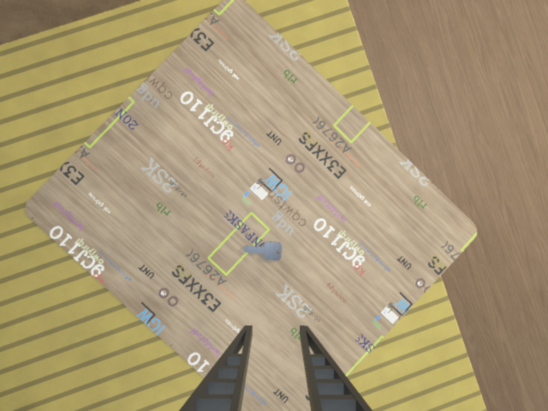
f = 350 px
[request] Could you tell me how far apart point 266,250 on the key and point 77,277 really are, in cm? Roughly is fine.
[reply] Approx. 22 centimeters
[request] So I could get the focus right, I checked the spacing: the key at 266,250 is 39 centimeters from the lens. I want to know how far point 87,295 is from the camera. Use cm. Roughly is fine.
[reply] Approx. 39 centimeters
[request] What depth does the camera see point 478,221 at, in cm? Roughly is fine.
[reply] Approx. 124 centimeters
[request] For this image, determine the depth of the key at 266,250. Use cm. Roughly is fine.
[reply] 39 centimeters
